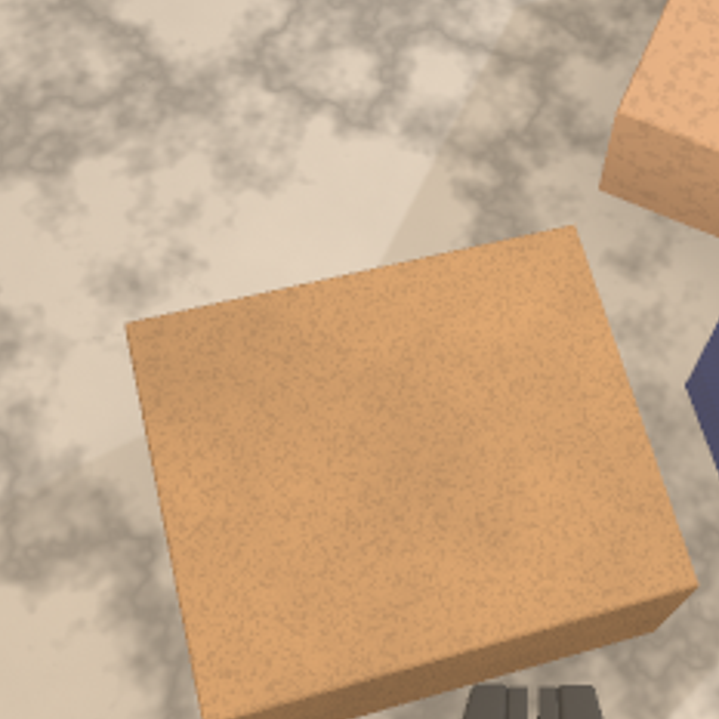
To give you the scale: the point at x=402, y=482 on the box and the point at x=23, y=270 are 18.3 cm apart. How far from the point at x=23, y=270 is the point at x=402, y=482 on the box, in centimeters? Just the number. 18.3
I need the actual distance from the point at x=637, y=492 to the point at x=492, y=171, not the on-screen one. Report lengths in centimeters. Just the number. 16.8
